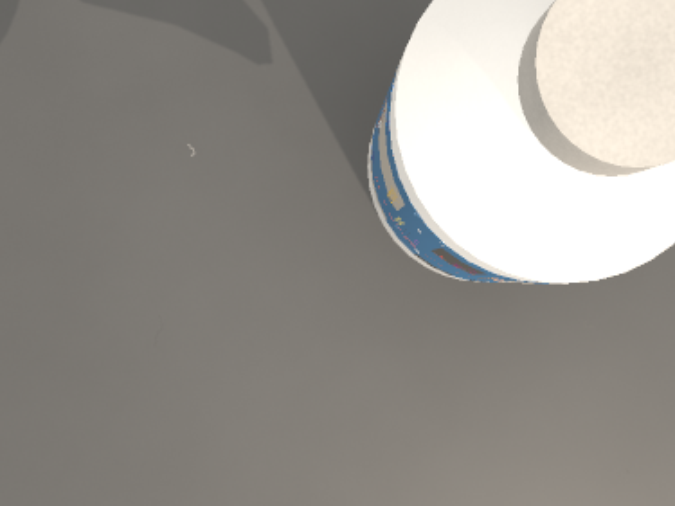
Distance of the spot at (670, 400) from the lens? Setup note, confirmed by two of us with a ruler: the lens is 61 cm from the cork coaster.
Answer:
Roughly 28.7 cm.
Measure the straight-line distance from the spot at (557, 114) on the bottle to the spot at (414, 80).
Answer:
approx 4.3 cm
